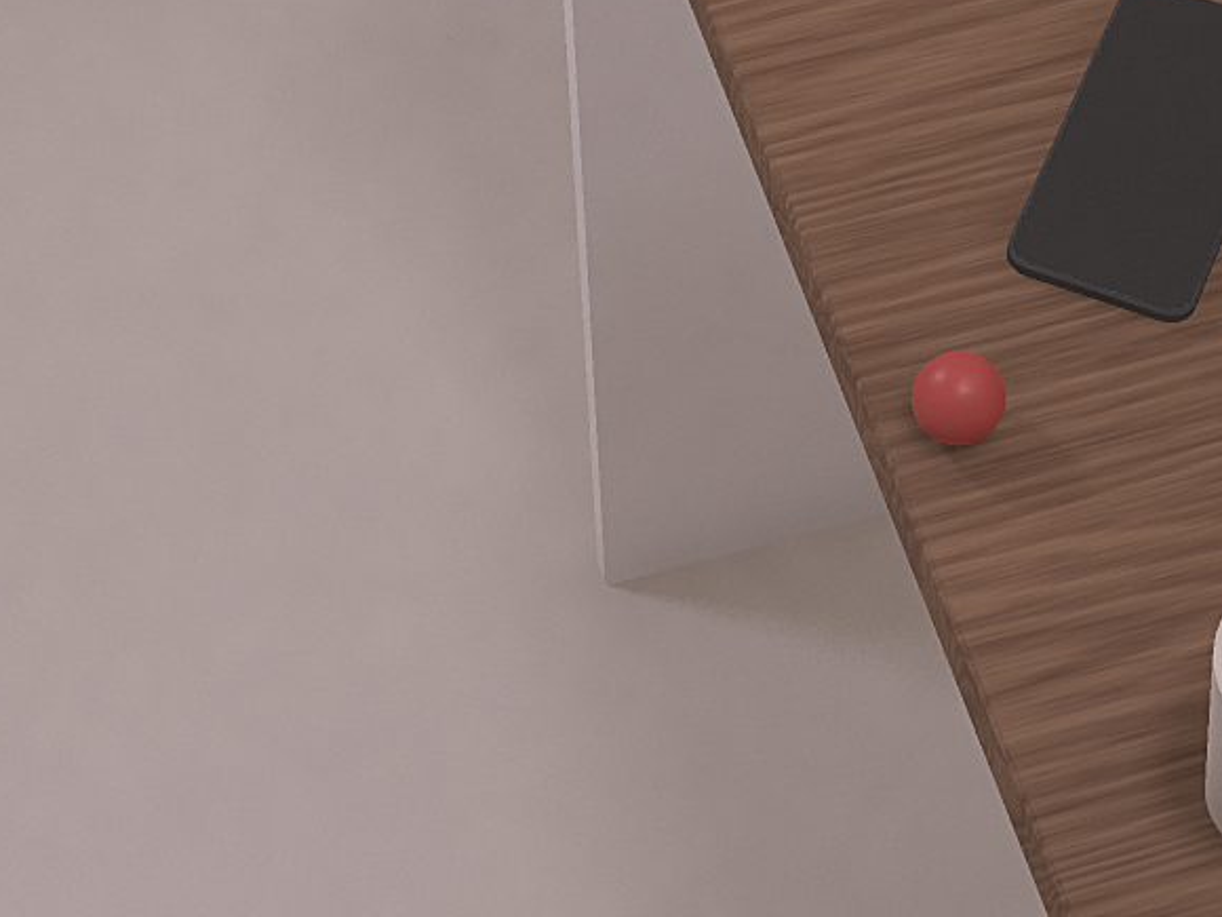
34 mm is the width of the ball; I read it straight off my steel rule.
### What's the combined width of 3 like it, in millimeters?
102 mm.

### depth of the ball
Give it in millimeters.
Approx. 1066 mm.

